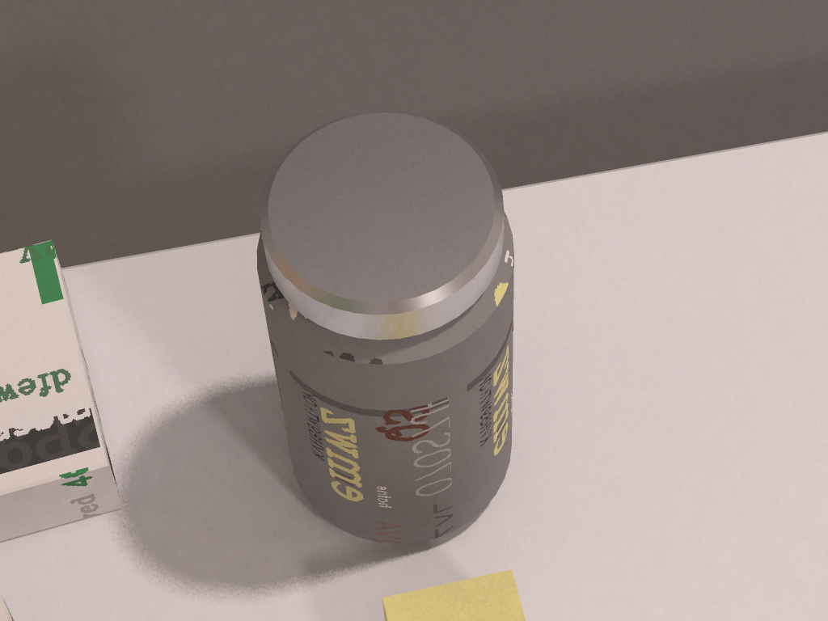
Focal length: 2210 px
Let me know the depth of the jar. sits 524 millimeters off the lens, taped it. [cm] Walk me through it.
Distance = 52.4 cm (given)
So the depth is 52.4 cm.
